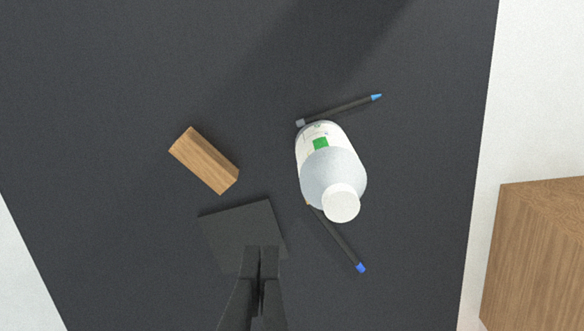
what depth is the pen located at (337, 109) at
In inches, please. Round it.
16 inches

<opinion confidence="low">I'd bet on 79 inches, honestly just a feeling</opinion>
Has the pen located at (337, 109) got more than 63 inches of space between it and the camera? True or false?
false

